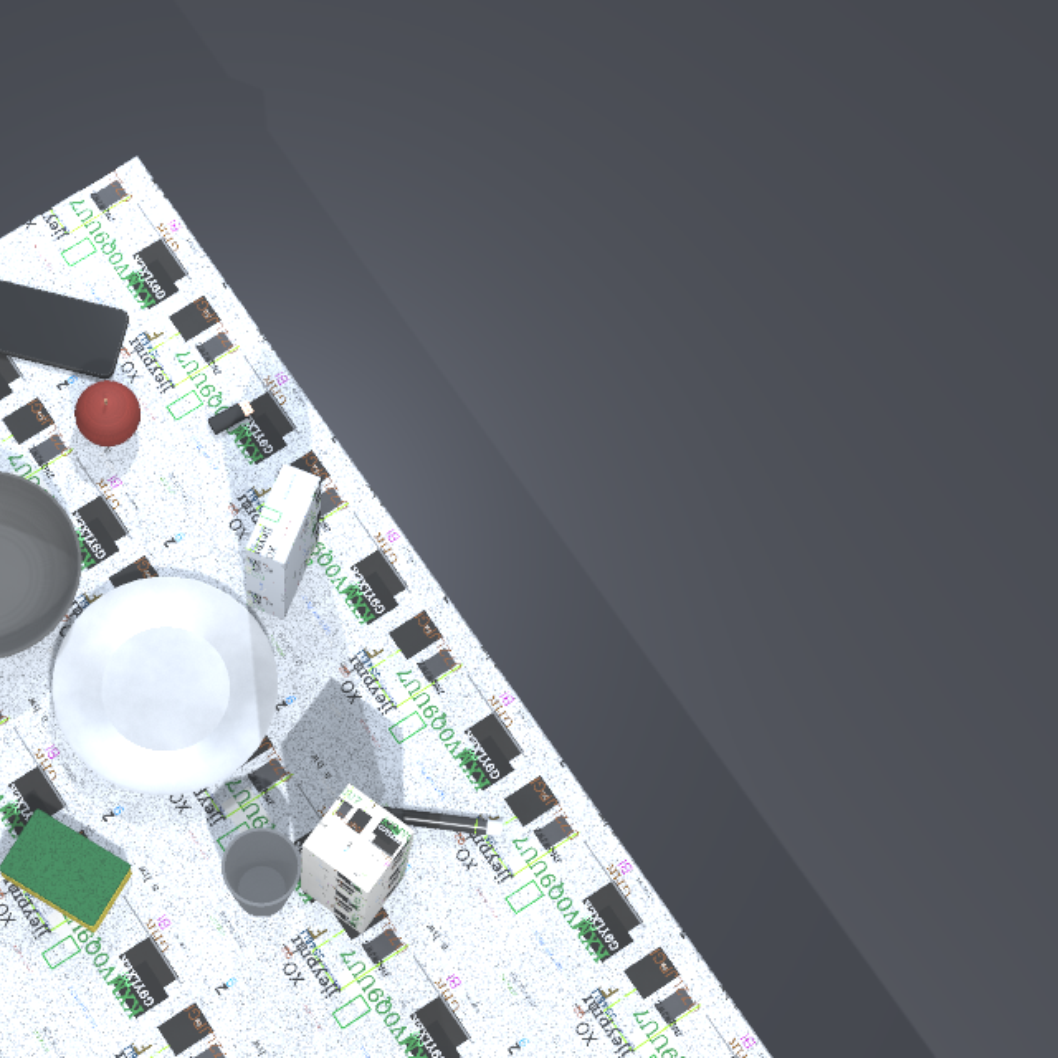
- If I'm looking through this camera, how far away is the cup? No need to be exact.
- 9 feet
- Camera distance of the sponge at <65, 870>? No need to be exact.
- 9 feet
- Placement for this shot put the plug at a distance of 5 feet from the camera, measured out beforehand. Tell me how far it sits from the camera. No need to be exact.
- 5 feet
